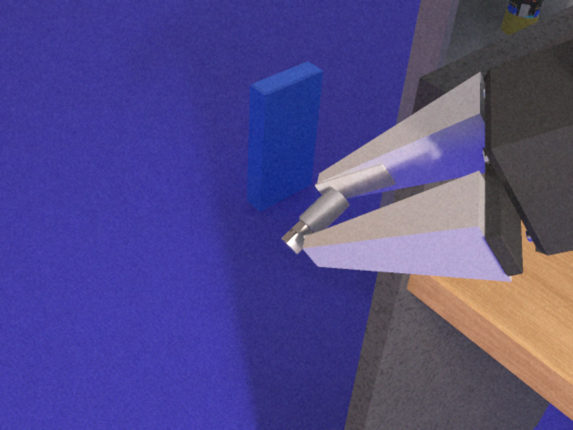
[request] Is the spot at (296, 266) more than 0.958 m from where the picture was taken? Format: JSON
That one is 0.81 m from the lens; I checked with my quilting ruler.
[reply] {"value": false}
